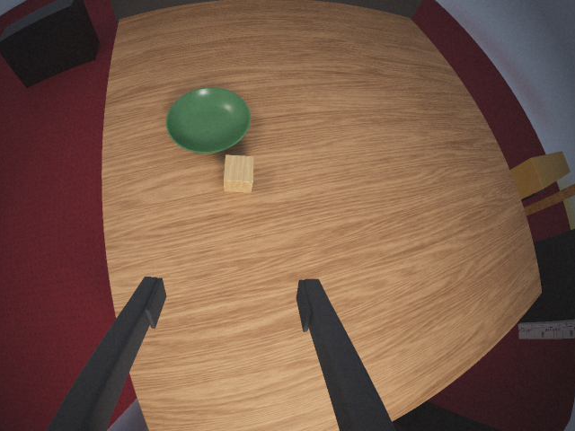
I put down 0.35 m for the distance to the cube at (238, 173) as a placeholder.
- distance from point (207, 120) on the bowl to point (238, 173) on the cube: 0.152 m.
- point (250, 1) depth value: 0.623 m.
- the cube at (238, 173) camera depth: 0.391 m.
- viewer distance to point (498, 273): 0.518 m.
